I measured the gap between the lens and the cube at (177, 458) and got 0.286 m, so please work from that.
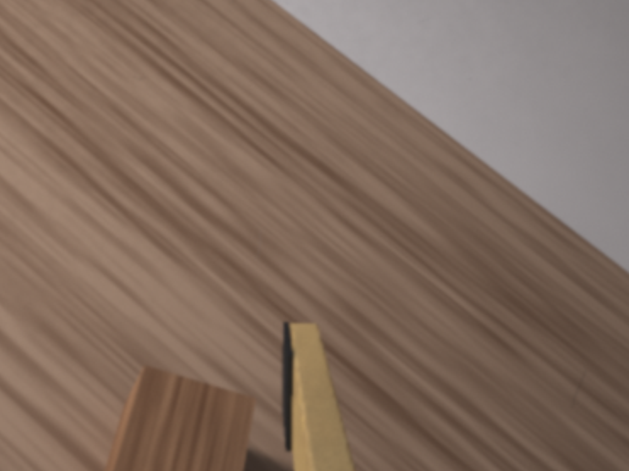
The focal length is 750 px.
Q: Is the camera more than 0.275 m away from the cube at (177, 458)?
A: yes
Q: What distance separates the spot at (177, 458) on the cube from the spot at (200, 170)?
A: 0.185 m
